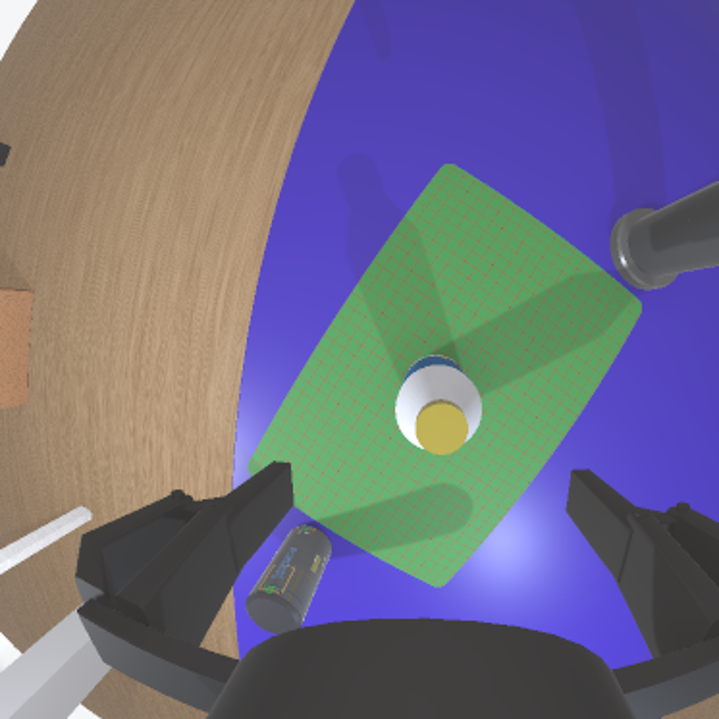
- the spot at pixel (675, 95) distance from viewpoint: 277 mm.
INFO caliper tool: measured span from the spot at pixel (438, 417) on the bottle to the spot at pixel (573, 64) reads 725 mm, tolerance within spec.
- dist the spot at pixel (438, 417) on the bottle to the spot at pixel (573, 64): 725 mm.
